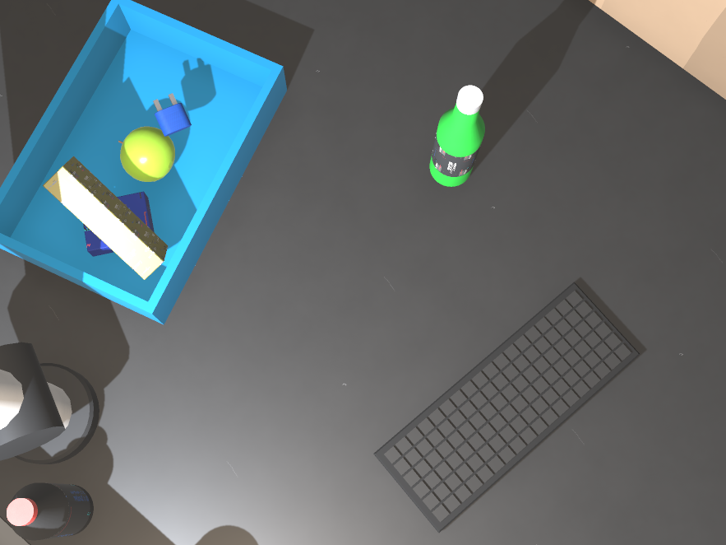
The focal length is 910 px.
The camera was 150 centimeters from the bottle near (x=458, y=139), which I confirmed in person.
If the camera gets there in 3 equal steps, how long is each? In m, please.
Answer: 0.5 meters
